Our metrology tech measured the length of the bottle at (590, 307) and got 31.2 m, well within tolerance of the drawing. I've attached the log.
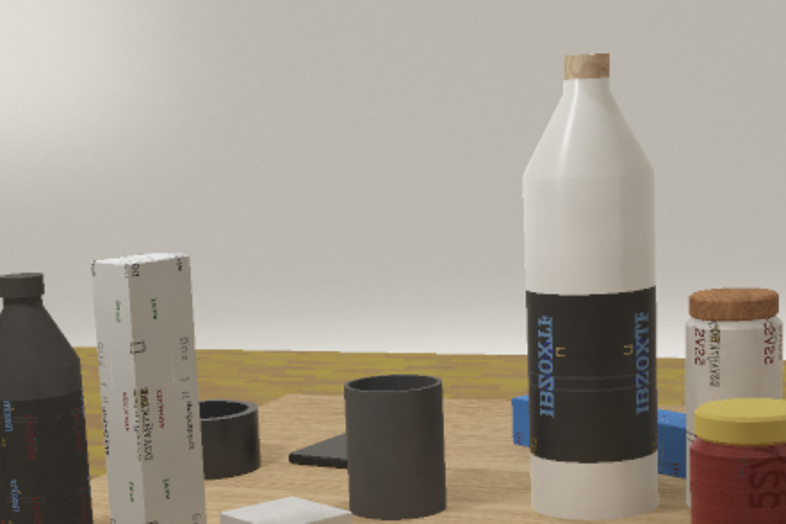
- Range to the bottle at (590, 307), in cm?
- Approximately 119.8 centimetres
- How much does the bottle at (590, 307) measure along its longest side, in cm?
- About 31.2 centimetres, going by the photo. Is 31.2 m a typo?
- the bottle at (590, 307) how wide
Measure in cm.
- Approximately 8.5 centimetres
